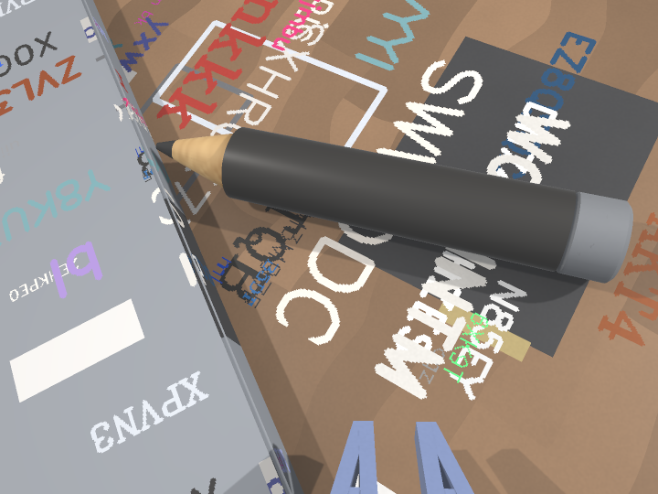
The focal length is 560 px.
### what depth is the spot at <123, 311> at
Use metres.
0.133 meters

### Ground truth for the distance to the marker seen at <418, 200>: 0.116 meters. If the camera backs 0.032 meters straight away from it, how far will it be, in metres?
0.148 meters

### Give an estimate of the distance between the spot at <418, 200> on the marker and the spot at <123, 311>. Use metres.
0.068 meters

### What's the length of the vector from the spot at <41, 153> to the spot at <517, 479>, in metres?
0.134 meters

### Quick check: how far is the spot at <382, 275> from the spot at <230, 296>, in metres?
0.036 meters

